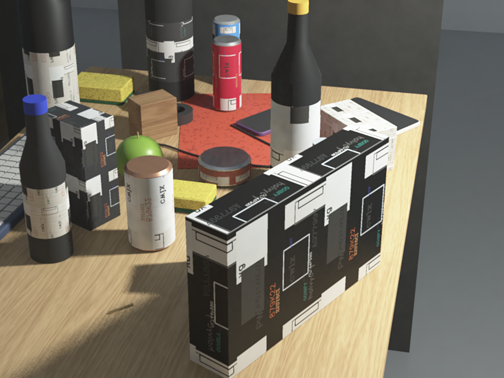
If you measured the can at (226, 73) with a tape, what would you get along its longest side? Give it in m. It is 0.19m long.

0.19m

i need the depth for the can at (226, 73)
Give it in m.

Approximately 2.34m

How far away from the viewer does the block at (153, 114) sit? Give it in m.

Approximately 2.22m

